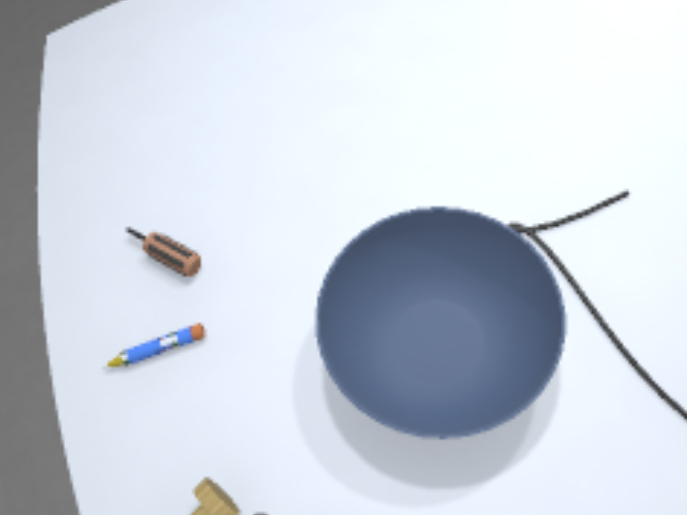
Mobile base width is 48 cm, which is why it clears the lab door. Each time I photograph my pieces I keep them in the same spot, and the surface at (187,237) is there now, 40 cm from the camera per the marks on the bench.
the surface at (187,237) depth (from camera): 40 cm
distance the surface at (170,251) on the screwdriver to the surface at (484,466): 24 cm
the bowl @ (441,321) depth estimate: 34 cm
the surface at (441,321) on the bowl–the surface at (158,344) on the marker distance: 18 cm
